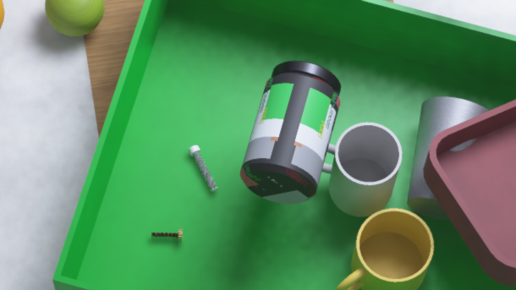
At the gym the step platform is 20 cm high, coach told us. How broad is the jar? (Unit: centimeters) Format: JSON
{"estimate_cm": 8}
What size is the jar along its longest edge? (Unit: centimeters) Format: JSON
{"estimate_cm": 15}
